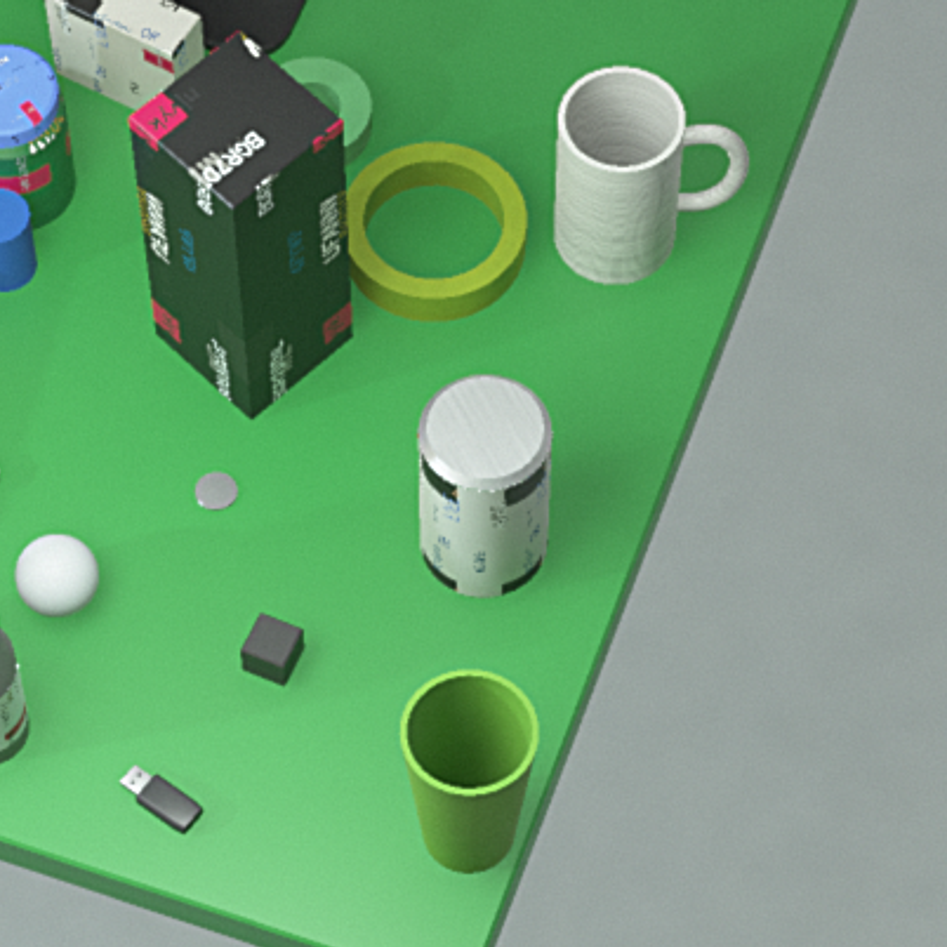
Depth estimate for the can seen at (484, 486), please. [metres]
about 1.96 m
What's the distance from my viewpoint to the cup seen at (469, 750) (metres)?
about 1.98 m
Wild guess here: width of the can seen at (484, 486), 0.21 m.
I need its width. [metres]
about 0.06 m
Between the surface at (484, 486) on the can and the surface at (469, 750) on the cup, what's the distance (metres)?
about 0.13 m
